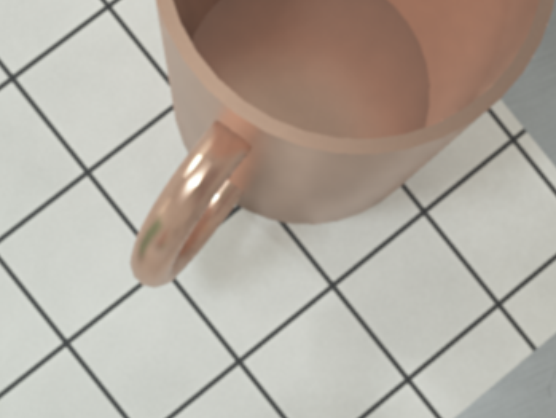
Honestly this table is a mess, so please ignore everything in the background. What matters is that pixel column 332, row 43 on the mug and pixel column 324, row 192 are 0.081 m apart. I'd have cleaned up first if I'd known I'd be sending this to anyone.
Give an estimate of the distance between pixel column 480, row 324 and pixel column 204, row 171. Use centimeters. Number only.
13.1
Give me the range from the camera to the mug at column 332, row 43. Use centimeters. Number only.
31.1
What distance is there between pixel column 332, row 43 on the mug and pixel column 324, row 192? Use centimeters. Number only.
8.1
